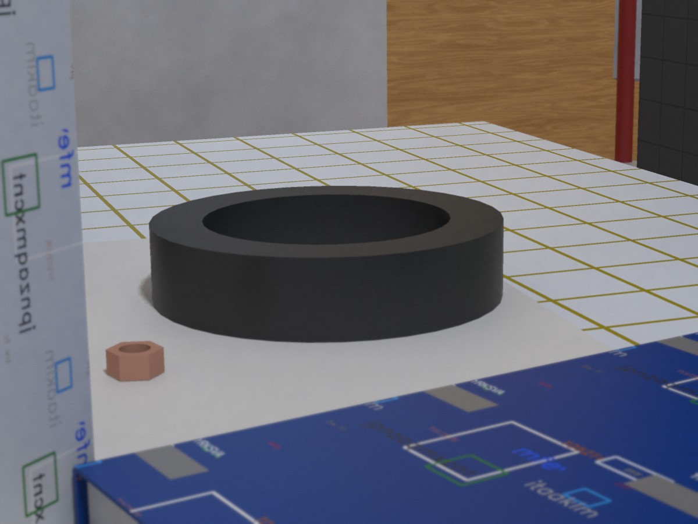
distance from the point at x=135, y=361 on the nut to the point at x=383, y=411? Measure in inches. Looks like 3.6 inches.
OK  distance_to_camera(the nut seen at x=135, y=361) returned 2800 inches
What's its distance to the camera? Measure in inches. About 14.8 inches, going by the photo. Is 2800 inches a typo?
